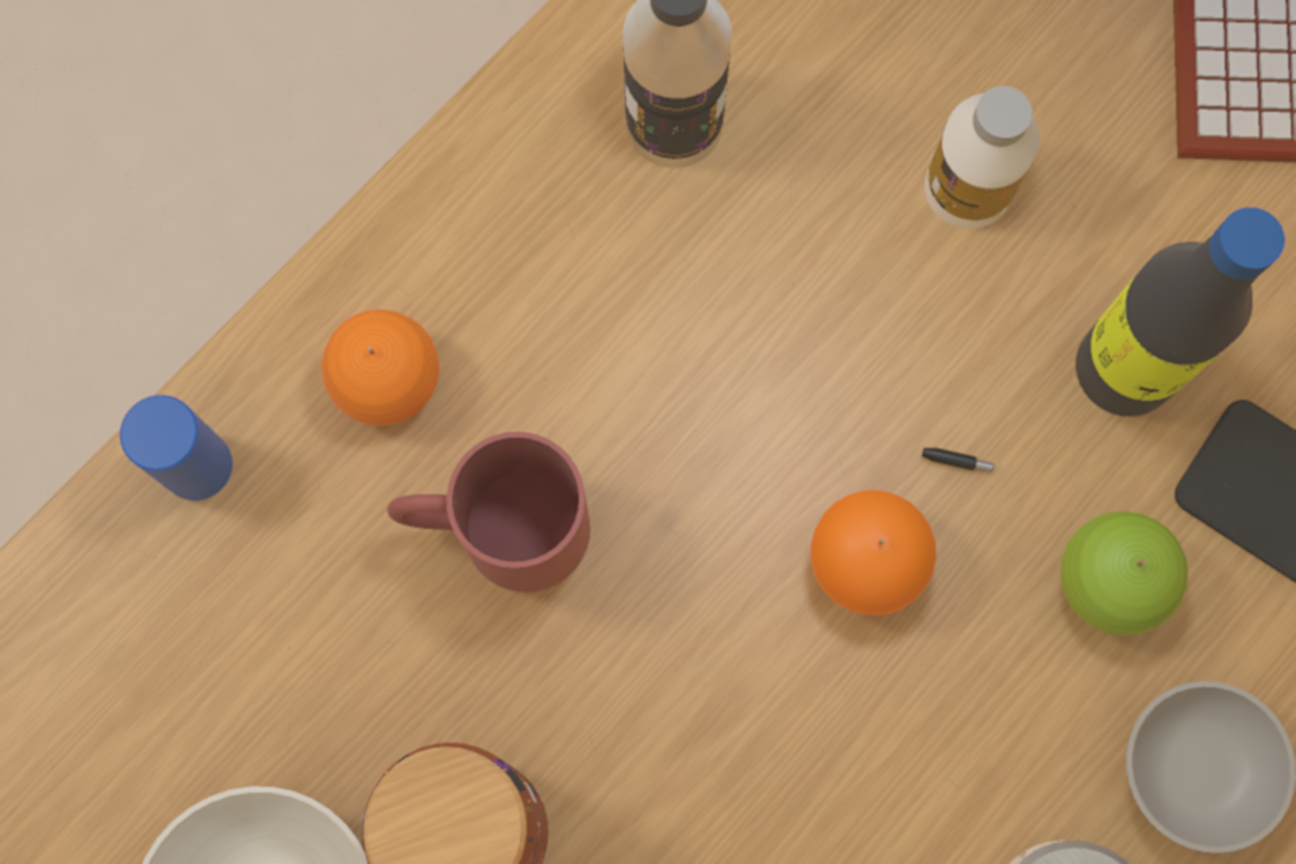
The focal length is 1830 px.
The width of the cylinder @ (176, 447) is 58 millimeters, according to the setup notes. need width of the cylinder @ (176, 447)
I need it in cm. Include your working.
Actual size ≈ 5.8 cm (given)
Answer: 5.8 cm
